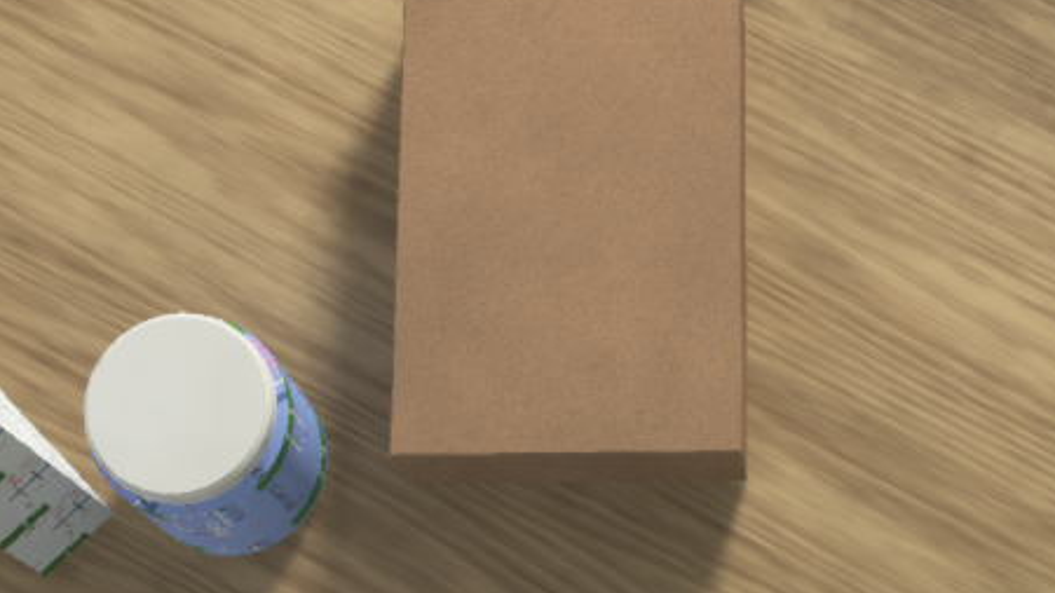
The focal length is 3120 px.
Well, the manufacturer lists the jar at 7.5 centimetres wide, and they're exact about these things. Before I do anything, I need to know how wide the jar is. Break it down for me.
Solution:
Physical size = 7.5 cm (as stated)
So the width is 7.5 cm.
